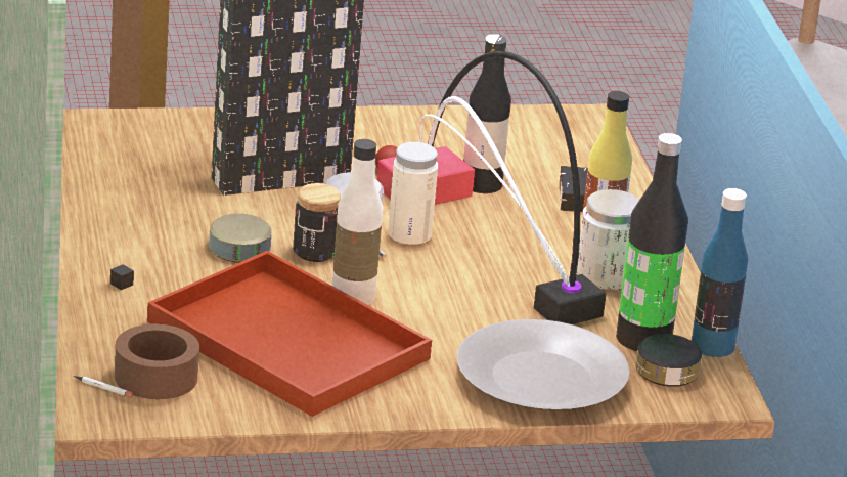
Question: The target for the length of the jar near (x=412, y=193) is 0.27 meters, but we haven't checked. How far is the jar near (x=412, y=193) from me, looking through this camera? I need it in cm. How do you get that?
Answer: True size ≈ 14.5 cm
Edge pixels: (409, 245), (417, 142)
Apparent size = √((417 − 409)² + (245 − 142)²) = 103 px
Focal length ≈ 3300 px
Distance from the camera = focal length × true size ÷ apparent size = 3300 × 14.5 ÷ 103 = 464.6 cm
